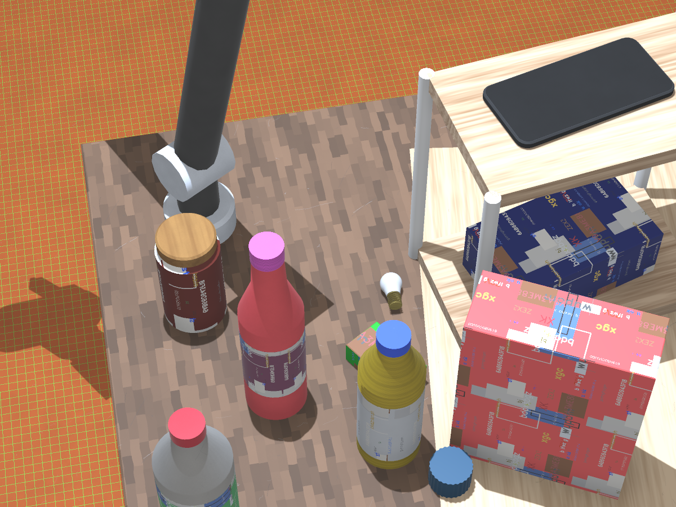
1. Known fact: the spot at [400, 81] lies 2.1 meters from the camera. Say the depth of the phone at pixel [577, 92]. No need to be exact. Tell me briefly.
Depth: 1.02 meters.
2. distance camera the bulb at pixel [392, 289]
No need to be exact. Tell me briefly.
It's 1.16 meters away.
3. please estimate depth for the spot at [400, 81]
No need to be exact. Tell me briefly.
2.1 meters, as you mentioned.
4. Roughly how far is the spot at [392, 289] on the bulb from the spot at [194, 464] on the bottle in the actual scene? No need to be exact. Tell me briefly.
I get 0.28 meters.
